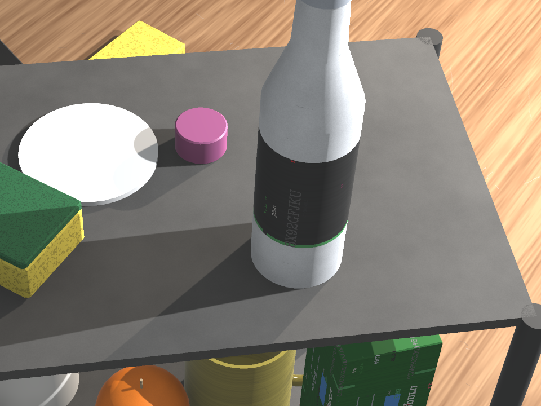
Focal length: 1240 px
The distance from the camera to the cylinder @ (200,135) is 84.7 cm.
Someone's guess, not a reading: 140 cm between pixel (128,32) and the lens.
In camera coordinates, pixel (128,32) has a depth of 137.1 cm.
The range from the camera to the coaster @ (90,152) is 85.4 cm.
